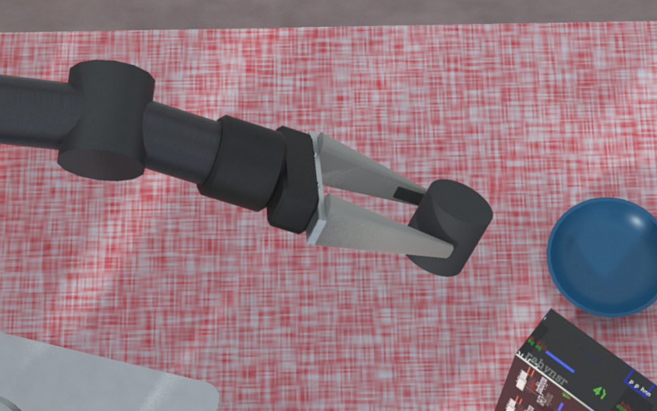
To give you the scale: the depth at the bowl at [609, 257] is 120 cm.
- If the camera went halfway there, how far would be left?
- 60 cm.
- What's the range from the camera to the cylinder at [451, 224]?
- ~108 cm.
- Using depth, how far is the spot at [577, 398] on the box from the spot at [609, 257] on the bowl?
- ~23 cm.
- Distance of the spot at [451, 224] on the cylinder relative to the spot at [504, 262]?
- ~14 cm.
